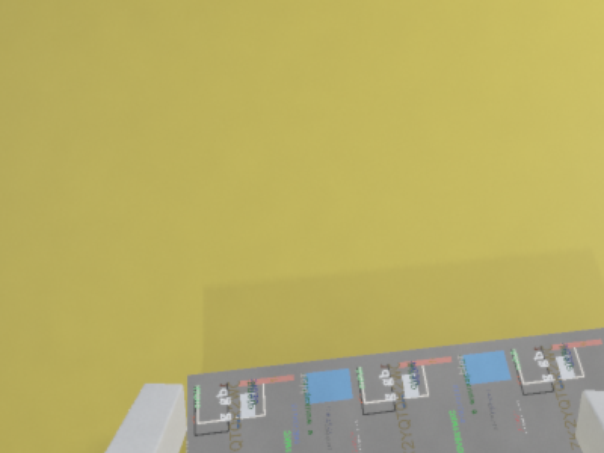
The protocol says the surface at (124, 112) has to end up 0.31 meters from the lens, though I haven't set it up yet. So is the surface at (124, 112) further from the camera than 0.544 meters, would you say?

No.

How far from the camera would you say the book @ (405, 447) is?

Around 0.294 meters.

